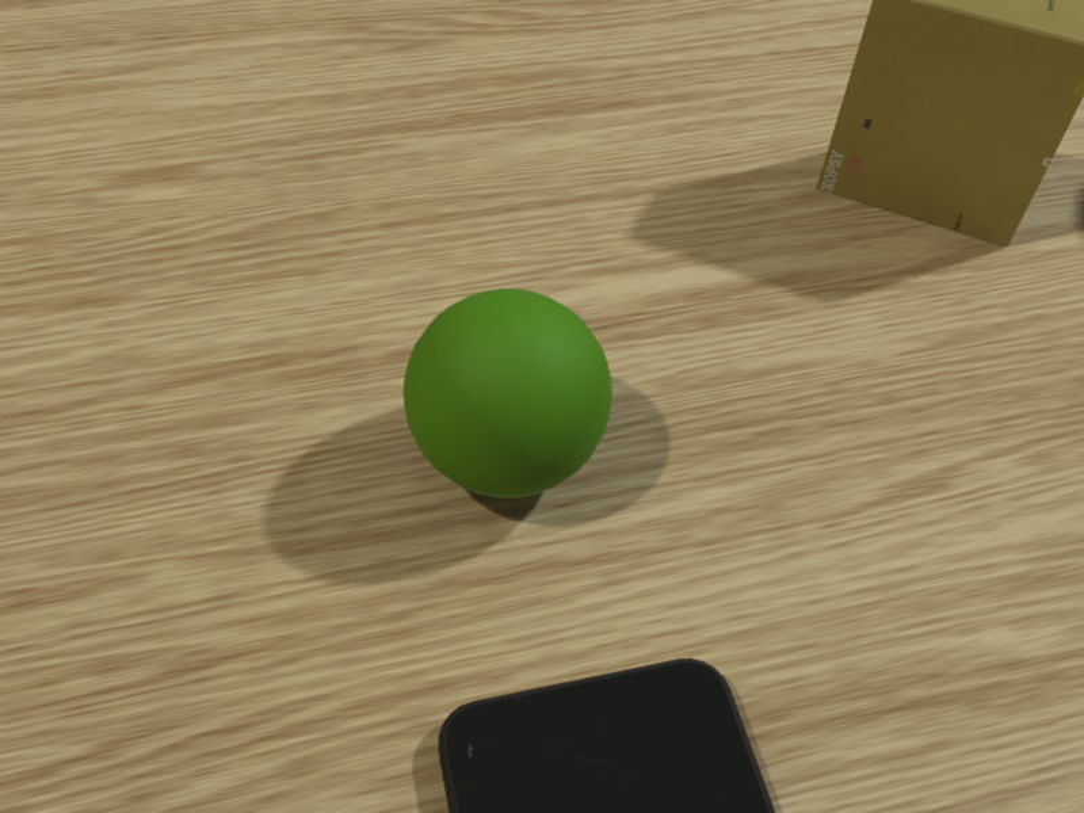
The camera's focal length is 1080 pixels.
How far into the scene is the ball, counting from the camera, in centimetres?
26.6cm.
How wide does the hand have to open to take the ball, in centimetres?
5.4cm.
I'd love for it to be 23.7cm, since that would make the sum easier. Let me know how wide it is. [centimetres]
5.4cm.
